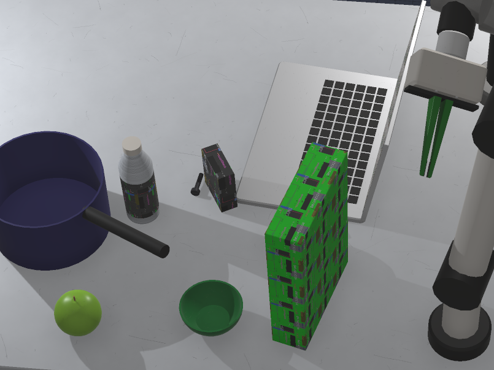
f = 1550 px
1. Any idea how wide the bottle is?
approximately 0.05 meters
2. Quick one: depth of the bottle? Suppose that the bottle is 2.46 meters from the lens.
2.46 meters
